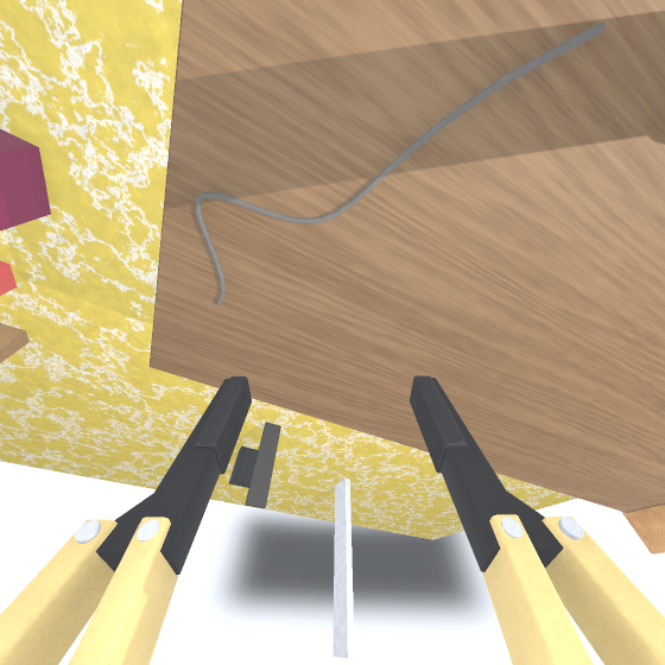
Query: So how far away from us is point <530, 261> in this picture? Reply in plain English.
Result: In camera coordinates, point <530, 261> has a depth of 299 millimetres.
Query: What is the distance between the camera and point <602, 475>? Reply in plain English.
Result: The range from the camera to point <602, 475> is 669 millimetres.
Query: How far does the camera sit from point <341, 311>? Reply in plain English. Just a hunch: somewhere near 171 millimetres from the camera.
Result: In camera coordinates, point <341, 311> has a depth of 352 millimetres.
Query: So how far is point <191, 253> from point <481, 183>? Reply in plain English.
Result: Between point <191, 253> and point <481, 183>, the distance is 320 millimetres.
